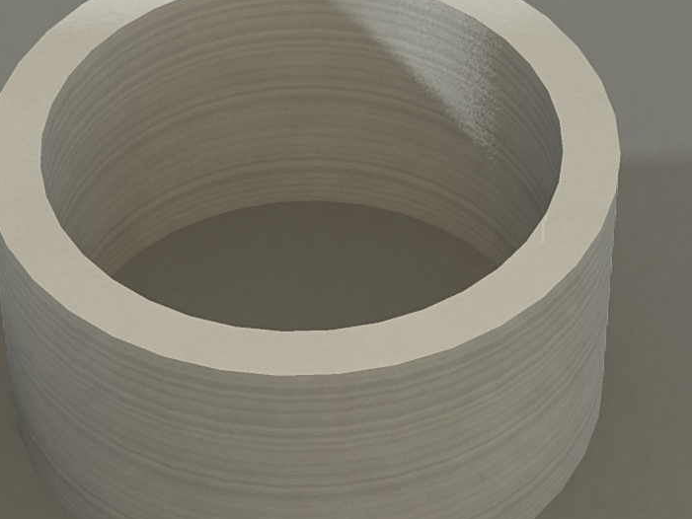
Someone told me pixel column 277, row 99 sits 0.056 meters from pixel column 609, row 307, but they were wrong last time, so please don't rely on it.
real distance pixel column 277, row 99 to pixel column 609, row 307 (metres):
0.063
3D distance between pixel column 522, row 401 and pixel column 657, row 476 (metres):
0.038
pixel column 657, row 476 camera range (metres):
0.461
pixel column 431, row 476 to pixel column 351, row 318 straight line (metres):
0.059
